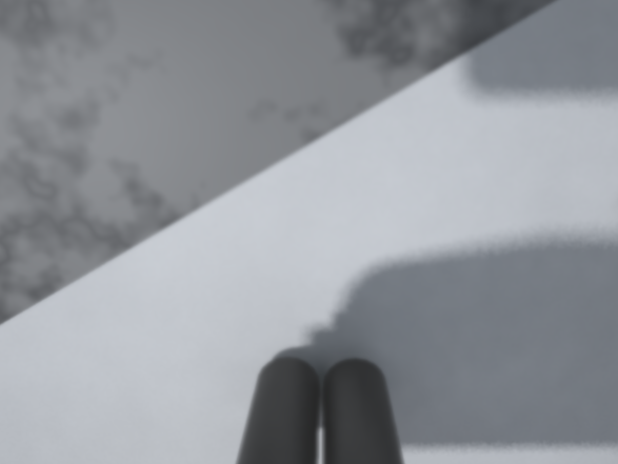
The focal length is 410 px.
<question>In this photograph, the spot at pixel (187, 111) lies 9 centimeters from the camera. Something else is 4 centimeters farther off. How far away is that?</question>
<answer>13 centimeters</answer>
